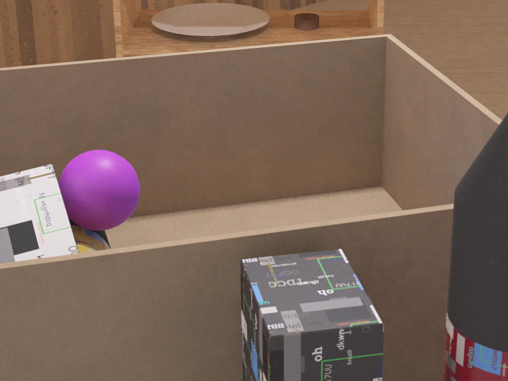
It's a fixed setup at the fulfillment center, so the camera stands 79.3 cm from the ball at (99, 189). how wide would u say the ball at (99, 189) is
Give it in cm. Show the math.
Depth = 79.3 cm (from the question)
Opposite edges: (62, 200), (137, 178)
Size in the image = √((137 - 62)² + (200 - 178)²) = 78 px
Focal length ≈ 1140 px
True size = depth · size in the image / focal length = 79.3 · 78 / 1140 = 5.4 cm
